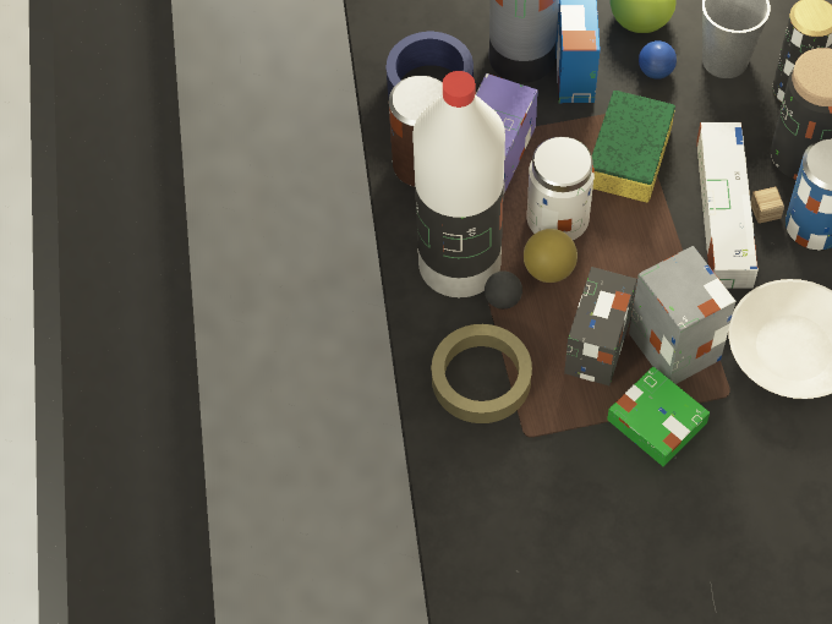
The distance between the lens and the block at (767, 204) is 188 cm.
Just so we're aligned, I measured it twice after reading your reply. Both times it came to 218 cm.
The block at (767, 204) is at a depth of 218 cm.
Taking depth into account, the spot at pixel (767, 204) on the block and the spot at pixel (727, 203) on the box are 5 cm apart.
